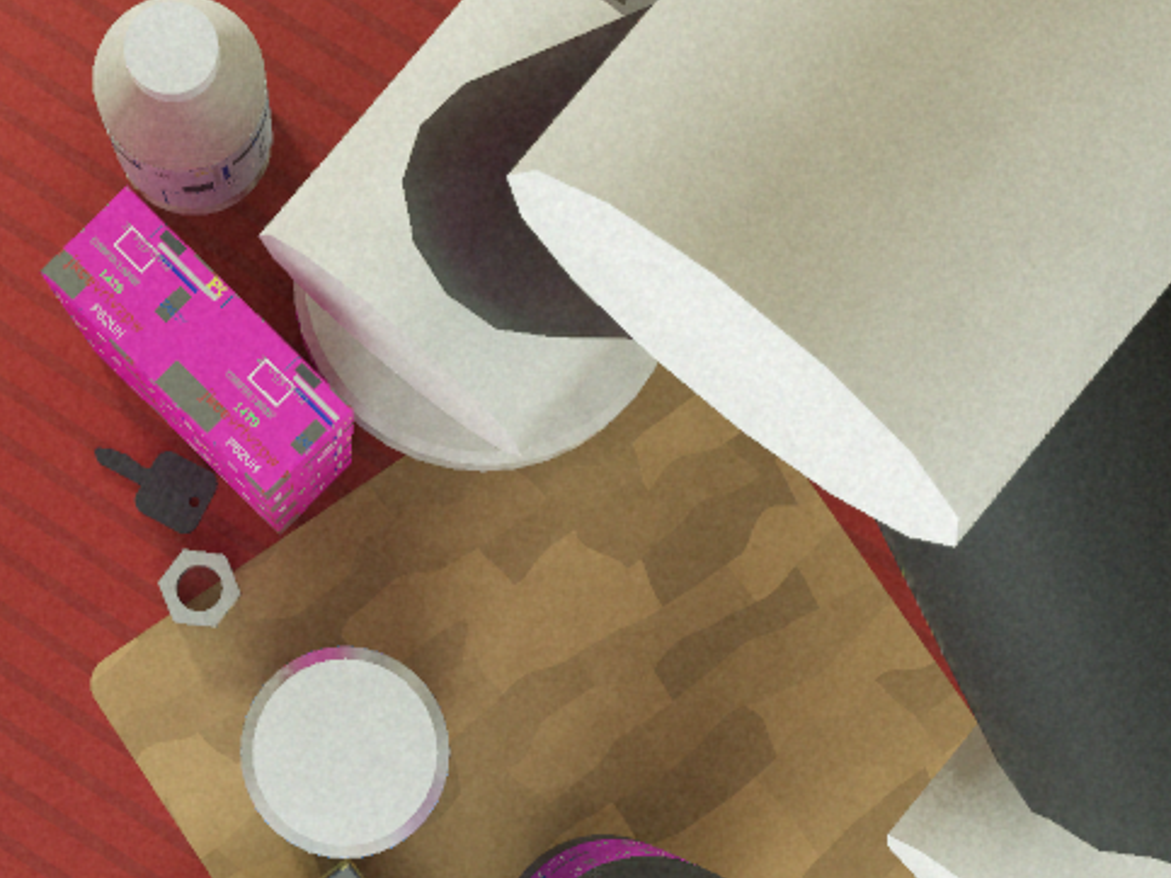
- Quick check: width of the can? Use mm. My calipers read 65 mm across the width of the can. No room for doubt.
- 65 mm.
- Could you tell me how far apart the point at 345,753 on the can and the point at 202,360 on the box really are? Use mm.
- About 140 mm.
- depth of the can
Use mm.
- About 892 mm.
